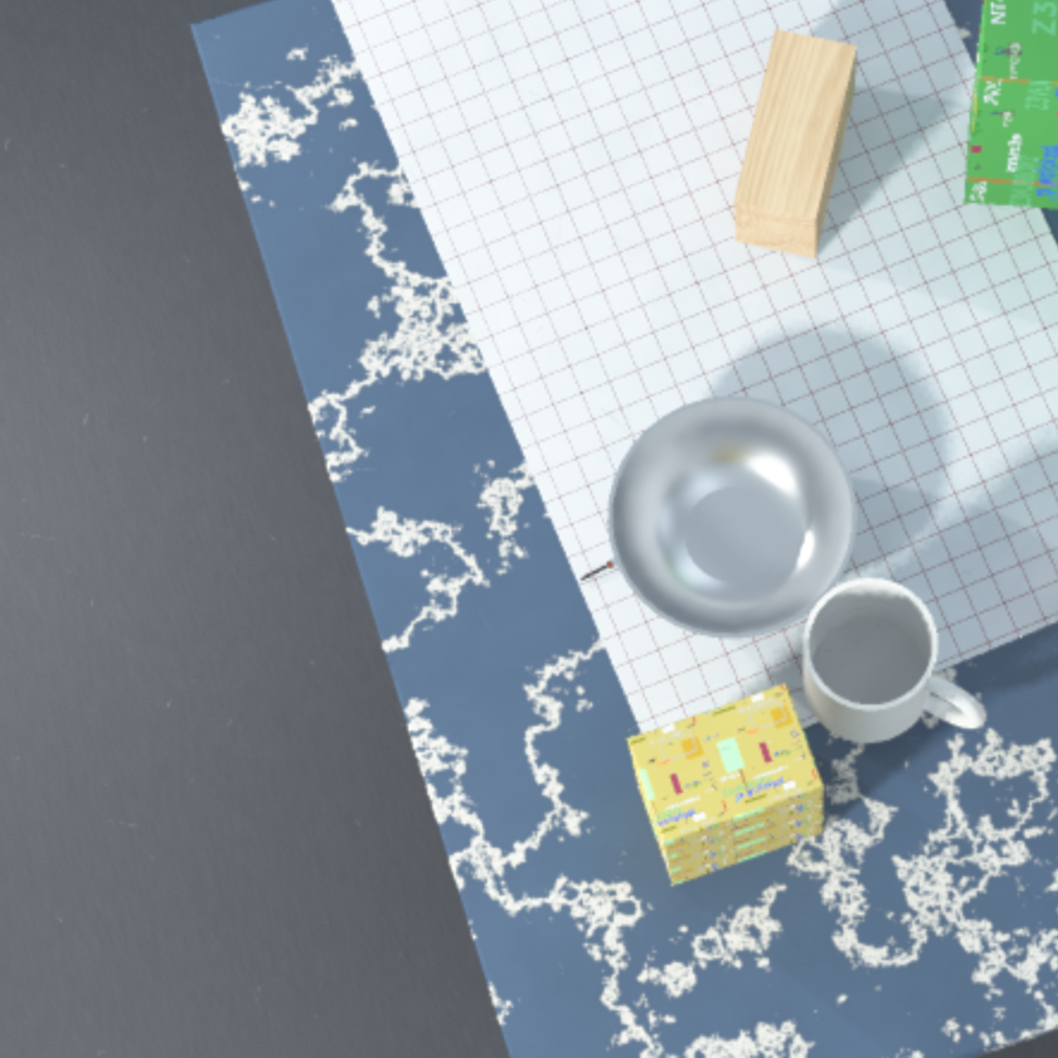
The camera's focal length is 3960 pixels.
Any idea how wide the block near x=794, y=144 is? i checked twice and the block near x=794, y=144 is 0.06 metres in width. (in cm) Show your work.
Actual size = 6.0 cm, as given
No estimate is needed, so the answer is 6.0 cm.
